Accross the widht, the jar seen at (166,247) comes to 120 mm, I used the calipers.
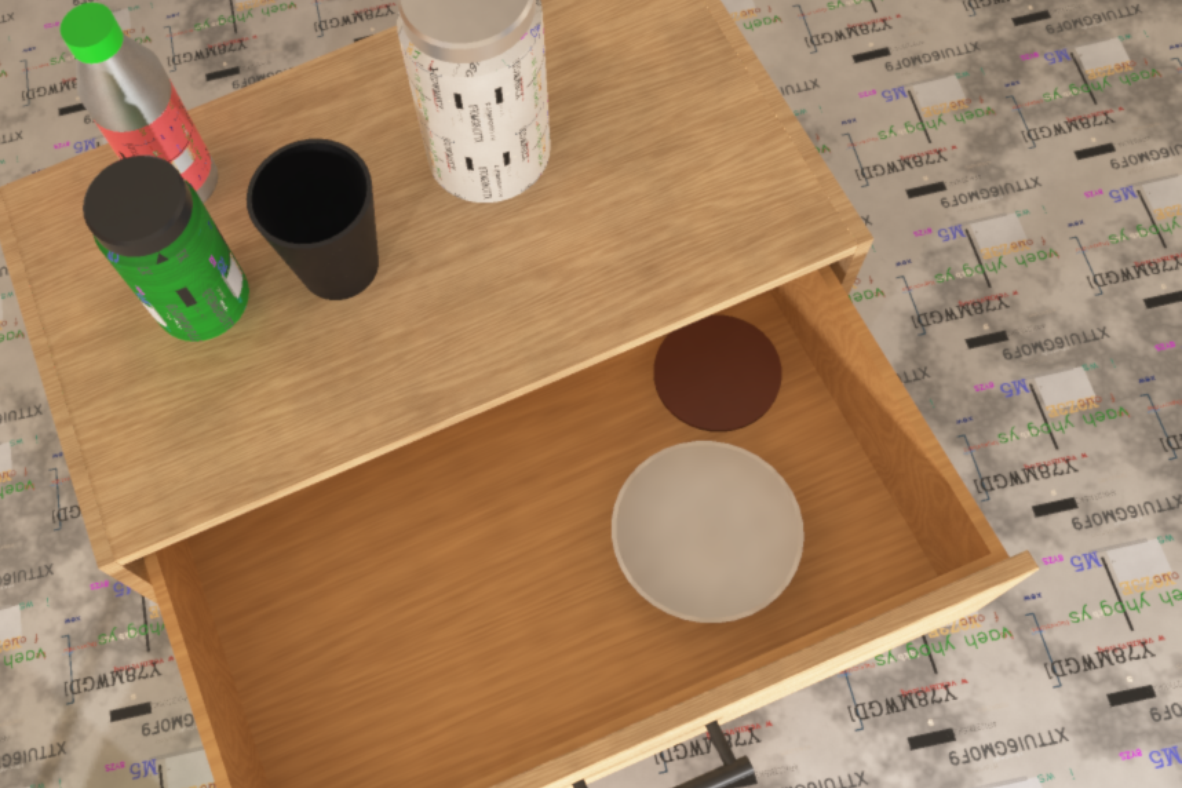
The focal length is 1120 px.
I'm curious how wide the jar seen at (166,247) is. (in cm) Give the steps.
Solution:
True span = 12.0 cm, as given
There's nothing to calculate: the width is 12.0 cm.
